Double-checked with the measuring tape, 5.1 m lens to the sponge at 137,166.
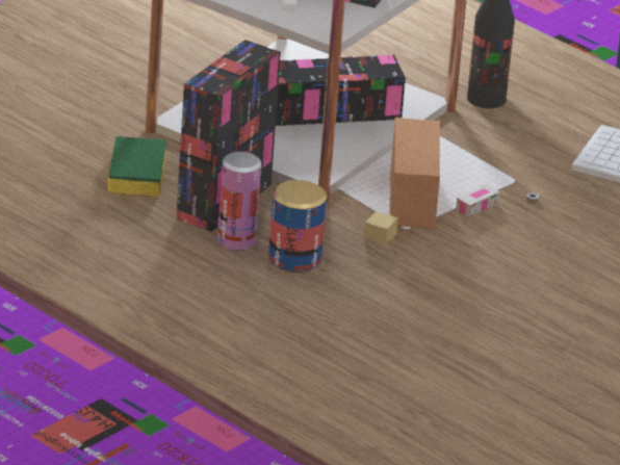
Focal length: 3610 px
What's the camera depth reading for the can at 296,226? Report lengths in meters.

4.9 m

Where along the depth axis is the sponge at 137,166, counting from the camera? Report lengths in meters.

5.1 m

